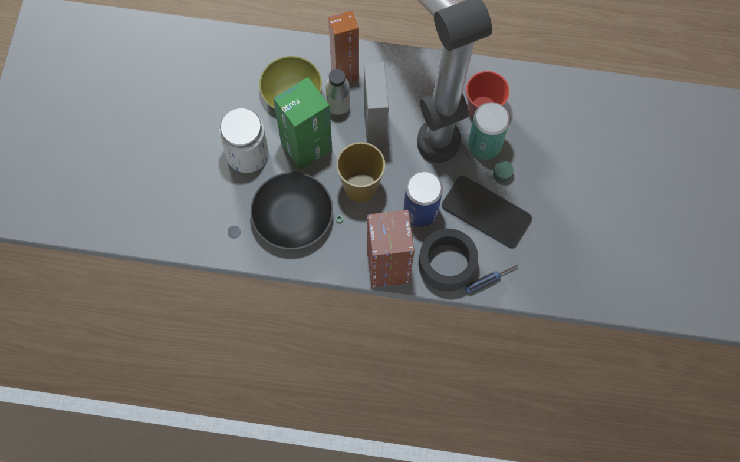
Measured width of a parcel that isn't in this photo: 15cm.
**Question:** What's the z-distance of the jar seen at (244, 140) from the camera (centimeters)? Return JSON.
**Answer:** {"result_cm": 191}

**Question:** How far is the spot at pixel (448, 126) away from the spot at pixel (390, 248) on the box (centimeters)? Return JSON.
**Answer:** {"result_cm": 28}

